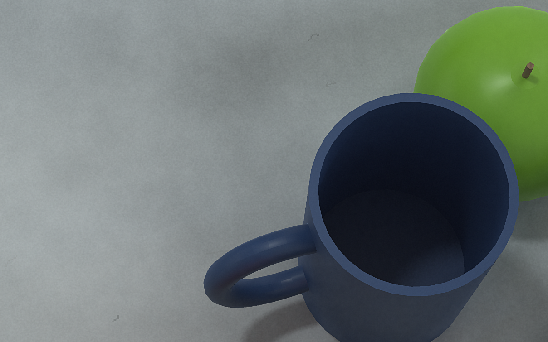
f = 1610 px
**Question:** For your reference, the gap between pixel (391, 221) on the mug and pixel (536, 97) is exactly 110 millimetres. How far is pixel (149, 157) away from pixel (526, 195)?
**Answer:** Pixel (149, 157) and pixel (526, 195) are 195 millimetres apart.

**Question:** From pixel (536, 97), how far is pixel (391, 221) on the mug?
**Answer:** From pixel (391, 221) on the mug to pixel (536, 97) it is 110 millimetres.

